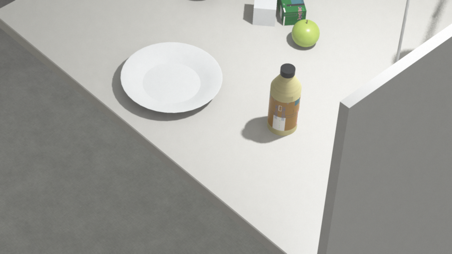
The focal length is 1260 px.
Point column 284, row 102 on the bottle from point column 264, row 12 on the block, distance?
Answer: around 0.34 meters
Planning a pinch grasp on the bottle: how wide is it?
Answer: around 0.06 meters
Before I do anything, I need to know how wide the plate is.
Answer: around 0.21 meters
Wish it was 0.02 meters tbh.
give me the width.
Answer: around 0.21 meters
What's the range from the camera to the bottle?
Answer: around 2.51 meters
